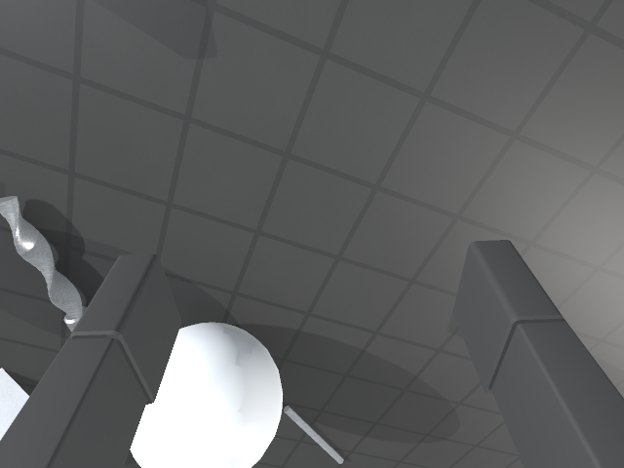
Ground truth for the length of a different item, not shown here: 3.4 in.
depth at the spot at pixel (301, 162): 6 in.
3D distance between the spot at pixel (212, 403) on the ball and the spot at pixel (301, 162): 4 in.
